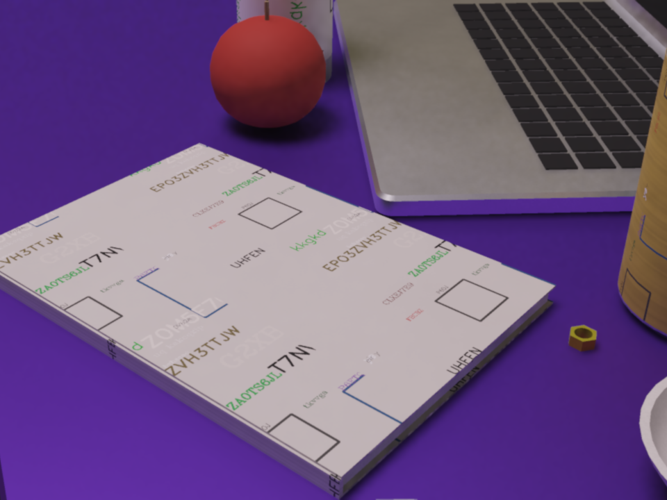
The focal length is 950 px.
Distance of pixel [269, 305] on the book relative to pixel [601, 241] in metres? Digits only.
0.163
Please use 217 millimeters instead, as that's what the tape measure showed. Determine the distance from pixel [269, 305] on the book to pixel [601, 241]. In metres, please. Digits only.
0.217
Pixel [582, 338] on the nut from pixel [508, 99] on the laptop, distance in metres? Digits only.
0.285
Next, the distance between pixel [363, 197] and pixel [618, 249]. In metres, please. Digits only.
0.163
